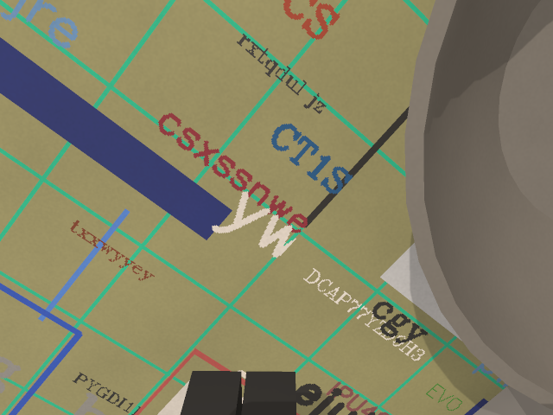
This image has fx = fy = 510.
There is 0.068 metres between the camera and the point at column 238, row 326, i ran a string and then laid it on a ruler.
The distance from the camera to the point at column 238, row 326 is 0.068 metres.
